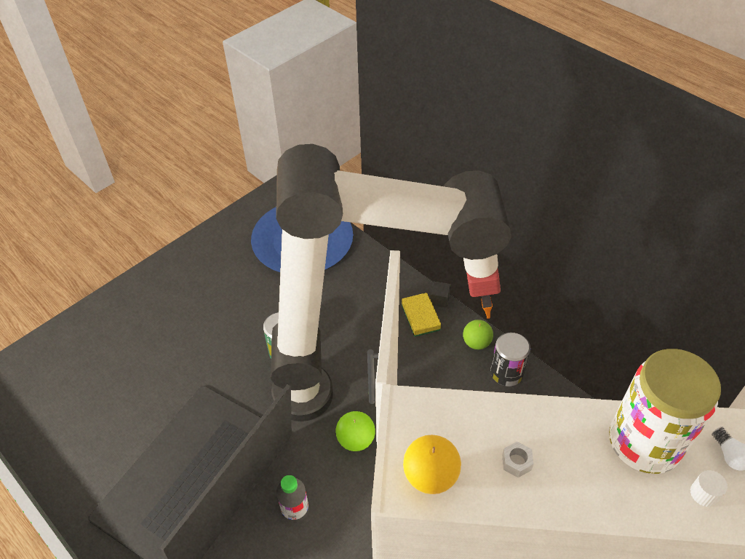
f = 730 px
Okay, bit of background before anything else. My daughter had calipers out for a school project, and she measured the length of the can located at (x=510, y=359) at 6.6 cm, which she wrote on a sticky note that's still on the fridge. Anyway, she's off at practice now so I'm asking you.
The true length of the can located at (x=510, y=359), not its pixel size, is 6.6 cm.
